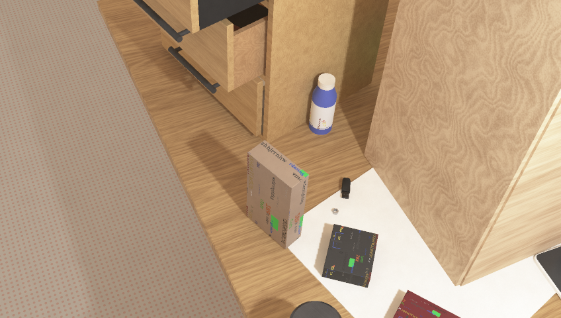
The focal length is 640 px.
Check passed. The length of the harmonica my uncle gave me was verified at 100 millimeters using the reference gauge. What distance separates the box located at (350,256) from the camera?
1008 millimeters.
